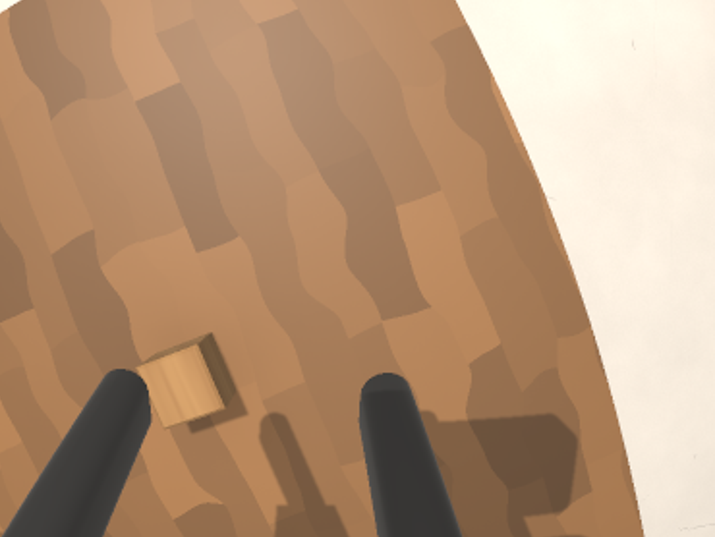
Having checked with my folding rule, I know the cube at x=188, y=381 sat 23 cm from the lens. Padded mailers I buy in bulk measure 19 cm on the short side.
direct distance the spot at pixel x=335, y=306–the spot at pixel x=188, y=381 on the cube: 7 cm
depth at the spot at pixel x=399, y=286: 26 cm
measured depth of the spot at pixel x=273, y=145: 25 cm
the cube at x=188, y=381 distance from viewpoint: 23 cm
